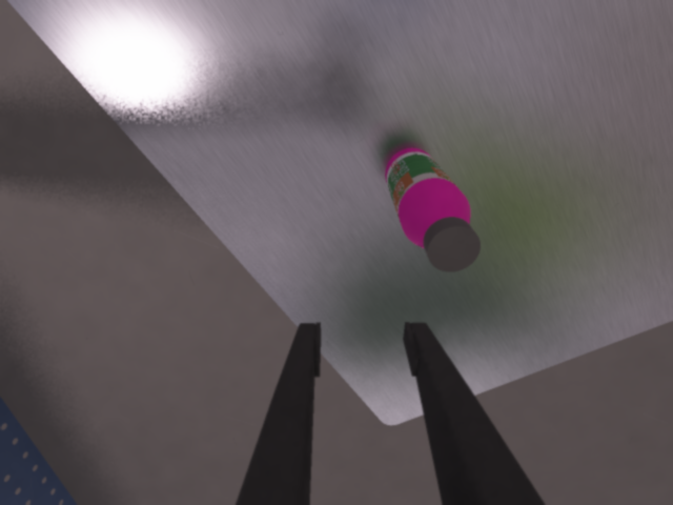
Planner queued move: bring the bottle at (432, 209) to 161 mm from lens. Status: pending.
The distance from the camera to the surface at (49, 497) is 577 mm.
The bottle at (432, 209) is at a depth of 220 mm.
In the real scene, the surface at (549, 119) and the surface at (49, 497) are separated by 868 mm, point to point.
